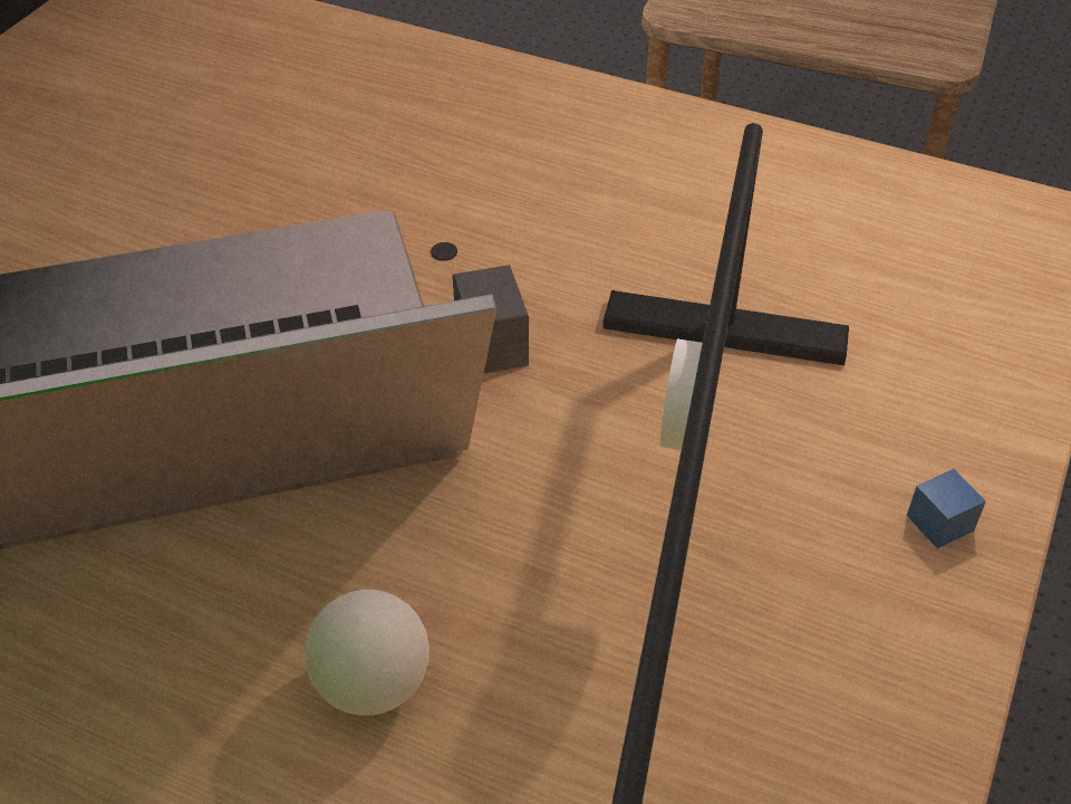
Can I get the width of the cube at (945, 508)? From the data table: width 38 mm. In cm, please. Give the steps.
Actual size = 3.8 cm (your figure)
There's nothing to calculate: the width is 3.8 cm.
